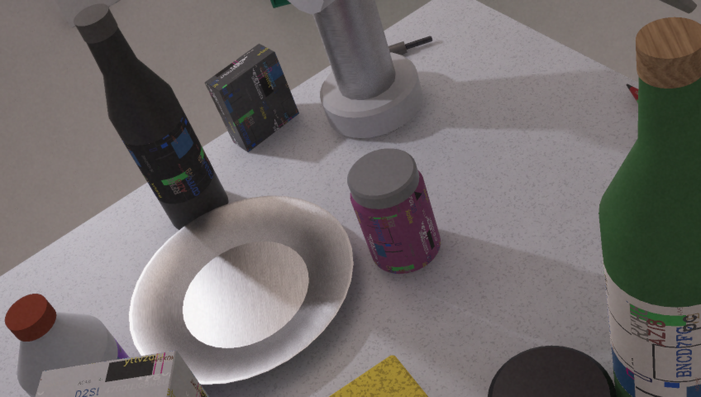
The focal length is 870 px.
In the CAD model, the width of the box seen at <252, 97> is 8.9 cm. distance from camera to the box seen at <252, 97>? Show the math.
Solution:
Actual span = 8.9 cm (from the question)
Edges: (222, 119), (283, 76)
Span in the image = √((283 - 222)² + (119 - 76)²) = 75 px
Distance = focal length · actual span / span in the image = 870 · 8.9 / 75 = 103.2 cm
